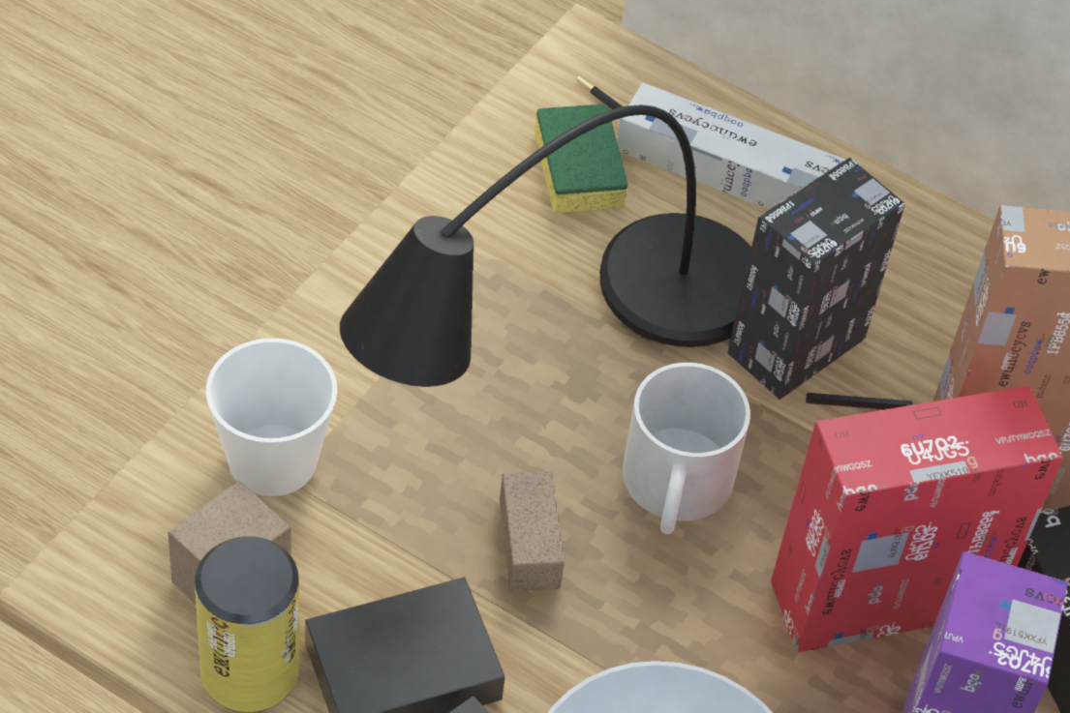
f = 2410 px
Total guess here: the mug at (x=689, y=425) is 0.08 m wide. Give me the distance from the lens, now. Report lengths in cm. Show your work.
Real span ~ 8.0 cm
Edge pixels: (629, 435), (739, 462)
Span in the image = sqrt((739 - 629)**2 + (462 - 435)**2) = 113 px
Distance from the camera = focal length * real span / span in the image = 2410 * 8.0 / 113 = 170.6 cm
